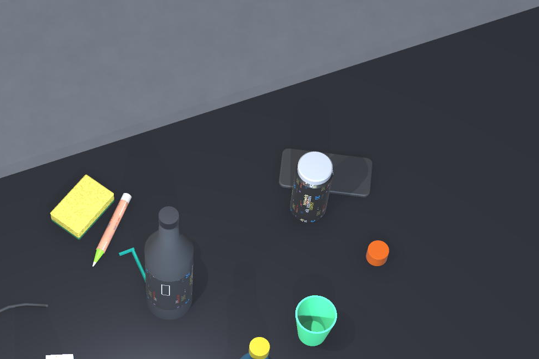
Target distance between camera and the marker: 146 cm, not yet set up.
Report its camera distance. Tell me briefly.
Close to 242 cm.
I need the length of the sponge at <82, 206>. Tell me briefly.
Around 10 cm long.
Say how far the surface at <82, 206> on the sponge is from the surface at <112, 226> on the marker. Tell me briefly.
Close to 6 cm.
